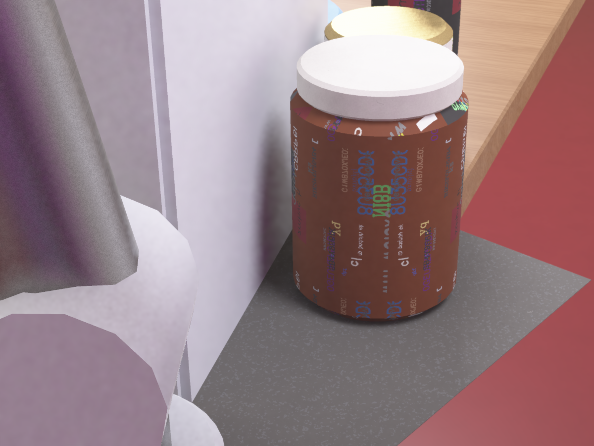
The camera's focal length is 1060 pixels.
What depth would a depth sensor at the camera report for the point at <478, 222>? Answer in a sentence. The distance between the lens and the point at <478, 222> is 91 inches.
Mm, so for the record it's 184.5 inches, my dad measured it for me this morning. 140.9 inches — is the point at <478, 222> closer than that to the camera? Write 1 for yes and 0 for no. 0
